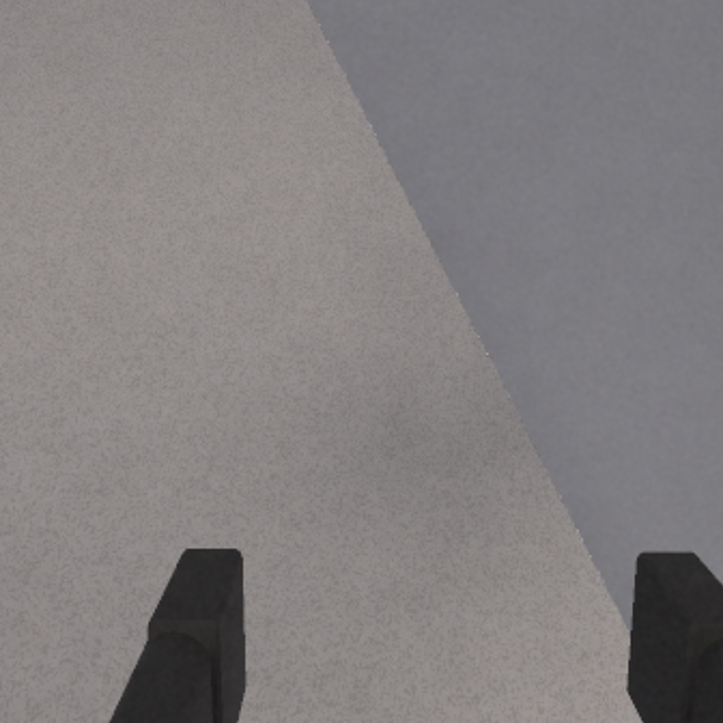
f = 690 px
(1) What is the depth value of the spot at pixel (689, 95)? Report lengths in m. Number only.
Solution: 2.05
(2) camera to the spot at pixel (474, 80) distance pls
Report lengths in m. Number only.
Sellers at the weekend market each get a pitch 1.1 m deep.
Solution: 1.907
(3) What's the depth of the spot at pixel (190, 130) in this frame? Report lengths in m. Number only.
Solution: 0.484
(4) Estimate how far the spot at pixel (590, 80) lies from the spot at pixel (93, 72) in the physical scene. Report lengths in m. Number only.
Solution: 1.859
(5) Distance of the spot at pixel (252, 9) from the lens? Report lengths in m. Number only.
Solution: 0.585
